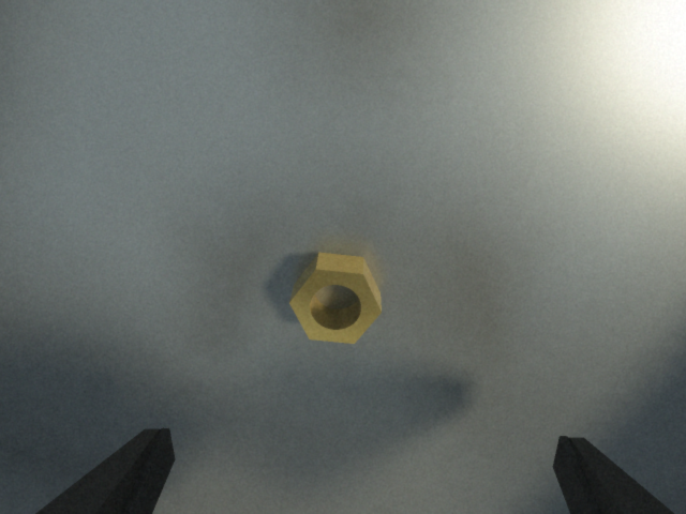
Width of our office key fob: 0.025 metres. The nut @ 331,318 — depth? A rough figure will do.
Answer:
The depth of the nut @ 331,318 is 0.12 metres.
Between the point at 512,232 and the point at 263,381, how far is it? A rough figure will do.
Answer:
As the crow flies, the point at 263,381 to the point at 512,232 is 0.07 metres.
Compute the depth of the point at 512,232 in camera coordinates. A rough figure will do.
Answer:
Relative to the camera, the point at 512,232 sits at a depth of 0.11 metres.
